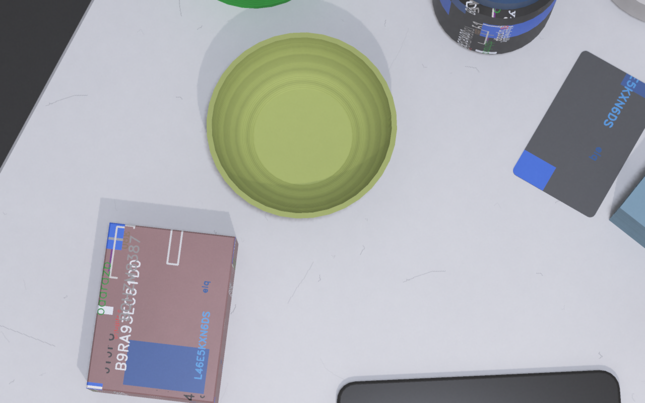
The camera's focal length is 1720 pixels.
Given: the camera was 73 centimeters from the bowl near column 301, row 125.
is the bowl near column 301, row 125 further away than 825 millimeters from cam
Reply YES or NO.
NO
